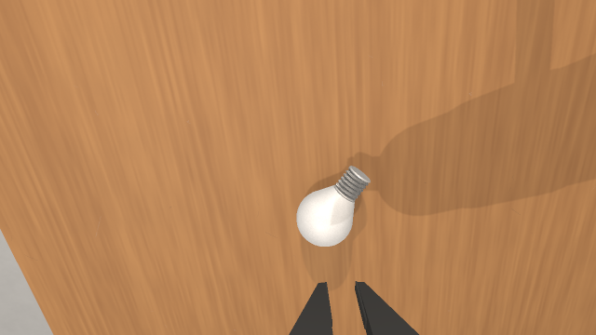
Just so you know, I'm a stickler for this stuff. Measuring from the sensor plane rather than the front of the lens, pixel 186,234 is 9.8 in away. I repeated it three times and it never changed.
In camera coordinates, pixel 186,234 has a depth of 9.8 in.
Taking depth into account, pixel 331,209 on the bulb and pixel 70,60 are 7.3 in apart.
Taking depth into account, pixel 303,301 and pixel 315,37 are 8.1 in apart.
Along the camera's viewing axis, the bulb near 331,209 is 8.1 in out.
